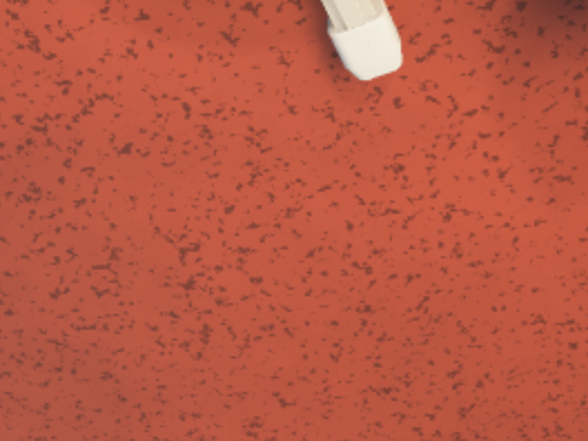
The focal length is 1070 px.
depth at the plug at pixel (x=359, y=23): 11.2 inches
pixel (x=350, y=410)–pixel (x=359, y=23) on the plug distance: 7.8 inches
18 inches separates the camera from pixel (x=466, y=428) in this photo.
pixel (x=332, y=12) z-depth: 11.4 inches
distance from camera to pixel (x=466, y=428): 18 inches
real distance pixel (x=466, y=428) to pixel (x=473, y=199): 5.3 inches
